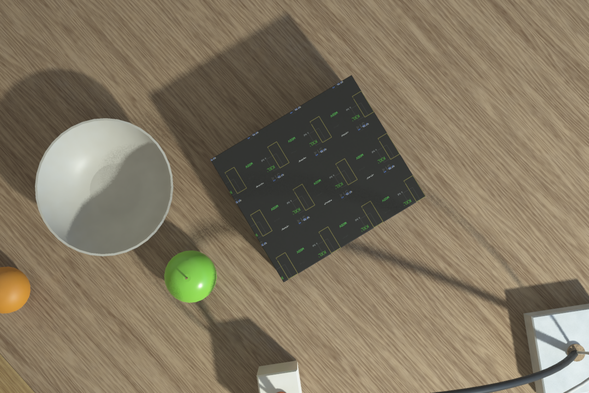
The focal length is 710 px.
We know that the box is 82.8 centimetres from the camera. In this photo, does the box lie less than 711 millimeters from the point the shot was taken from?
No.
